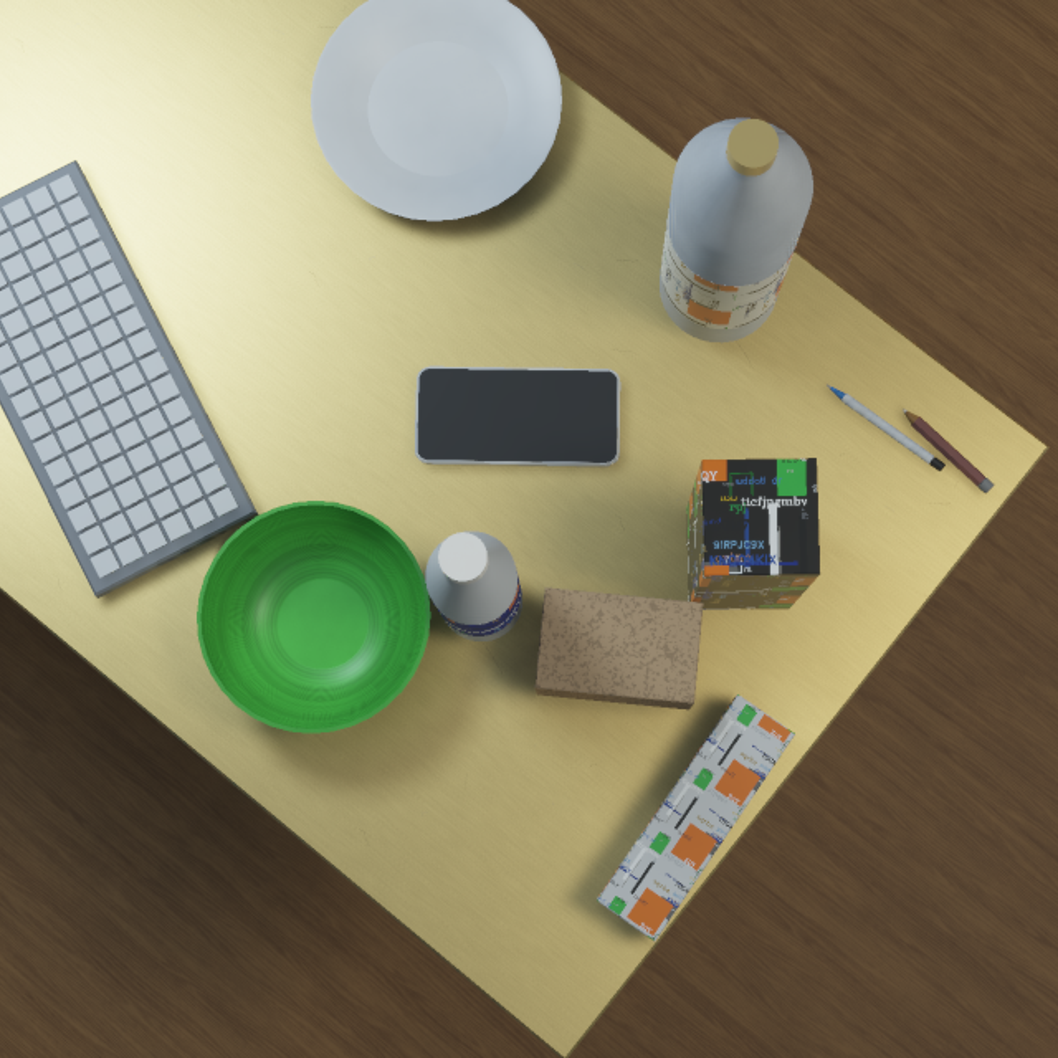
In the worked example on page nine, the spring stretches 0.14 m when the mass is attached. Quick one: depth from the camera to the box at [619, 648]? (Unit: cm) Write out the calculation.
Actual span ~ 7.4 cm
Opposite edges: (613, 702), (624, 595)
Span in pixels = sqrt((624 - 613)**2 + (702 - 595)**2) = 108 px
Focal length ~ 2050 px
Distance from the camera = focal length * actual span / span in pixels = 2050 * 7.4 / 108 = 140.5 cm
